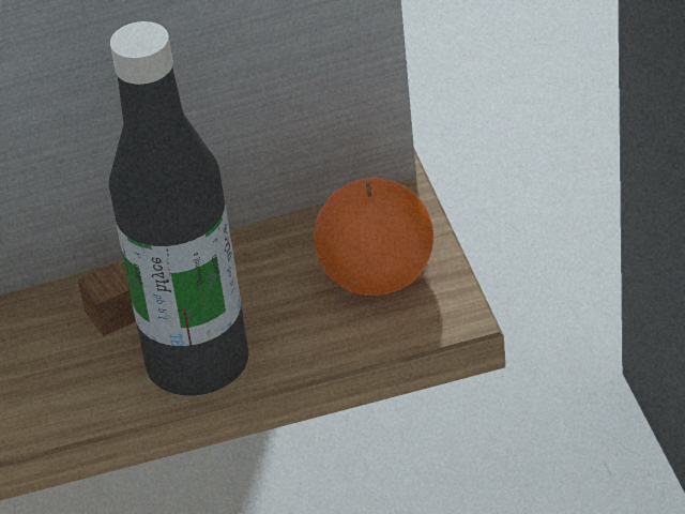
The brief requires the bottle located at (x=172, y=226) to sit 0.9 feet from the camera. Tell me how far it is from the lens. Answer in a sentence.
In camera coordinates, the bottle located at (x=172, y=226) has a depth of 4.2 feet.
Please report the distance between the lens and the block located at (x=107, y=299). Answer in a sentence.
The block located at (x=107, y=299) has a depth from the camera of 4.6 feet.
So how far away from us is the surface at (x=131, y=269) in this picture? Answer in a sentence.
The distance from the camera to the surface at (x=131, y=269) is 4.3 feet.
